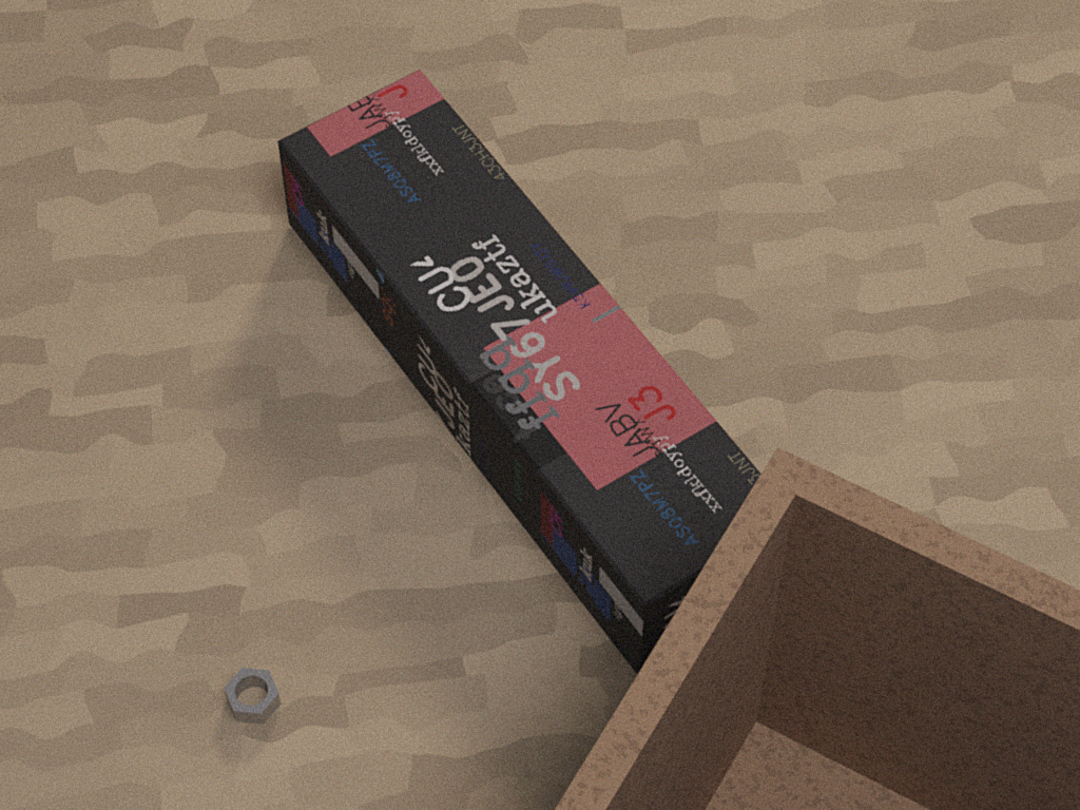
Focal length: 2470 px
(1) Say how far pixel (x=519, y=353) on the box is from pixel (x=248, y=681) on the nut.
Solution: 11.4cm.
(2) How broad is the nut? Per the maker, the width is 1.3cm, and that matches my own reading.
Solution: 1.3cm.
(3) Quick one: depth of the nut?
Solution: 64.7cm.
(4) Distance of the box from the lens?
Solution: 65.9cm.
